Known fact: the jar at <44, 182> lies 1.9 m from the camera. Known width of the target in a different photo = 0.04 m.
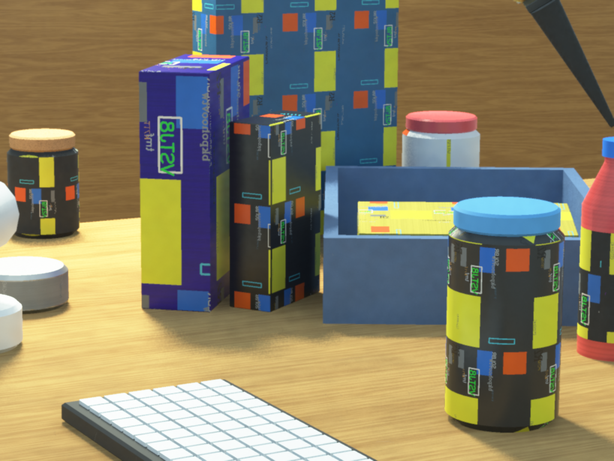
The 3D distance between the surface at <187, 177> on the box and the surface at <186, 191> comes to 0.01 m.
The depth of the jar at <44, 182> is 1.9 m.
